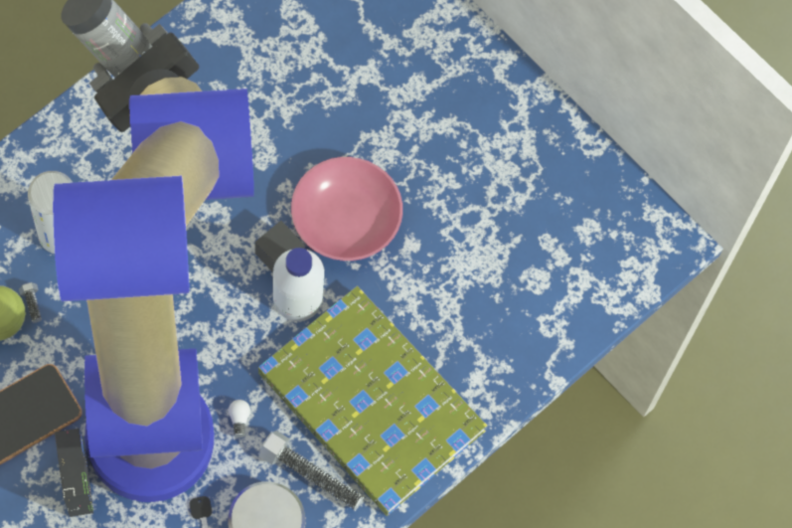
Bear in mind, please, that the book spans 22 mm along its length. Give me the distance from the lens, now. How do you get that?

22 mm can't be right, so I'll go by the picture.
True size ≈ 22.0 cm
Endpoints: (308, 327), (437, 472)
Size in the image = √((437 - 308)² + (472 - 327)²) = 194 px
Focal length ≈ 2270 px
Depth = focal length × true size / size in the image = 2270 × 22.0 / 194 = 257.4 cm
